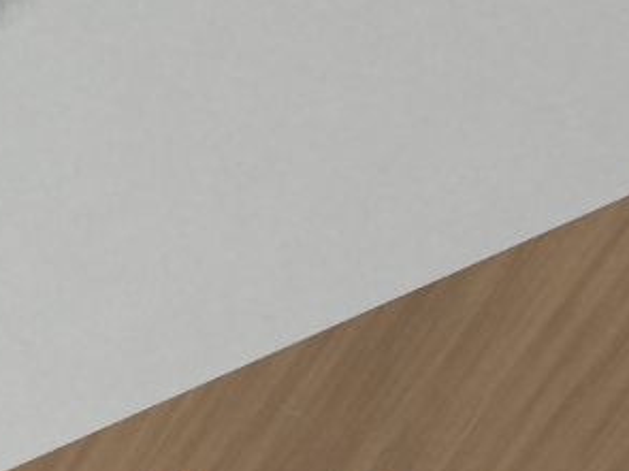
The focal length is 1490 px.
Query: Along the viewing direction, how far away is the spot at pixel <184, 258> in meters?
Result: Approximately 0.204 m.
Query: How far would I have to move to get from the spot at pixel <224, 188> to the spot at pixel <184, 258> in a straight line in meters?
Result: Approximately 0.012 m.
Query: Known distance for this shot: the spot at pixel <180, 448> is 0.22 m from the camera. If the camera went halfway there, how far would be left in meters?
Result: 0.11 m.
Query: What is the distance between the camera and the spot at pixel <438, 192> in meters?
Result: Approximately 0.205 m.
